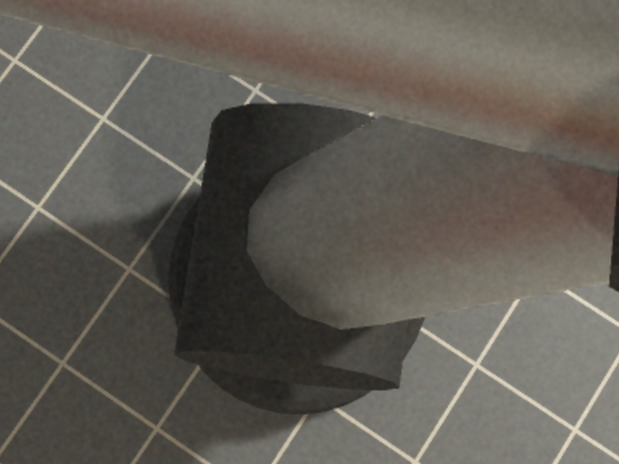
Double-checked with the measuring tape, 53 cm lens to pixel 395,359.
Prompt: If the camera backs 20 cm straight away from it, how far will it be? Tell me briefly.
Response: That would be 73 cm.

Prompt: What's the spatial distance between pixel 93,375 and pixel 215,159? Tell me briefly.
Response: The segment joining pixel 93,375 and pixel 215,159 has a length of 15.3 cm.

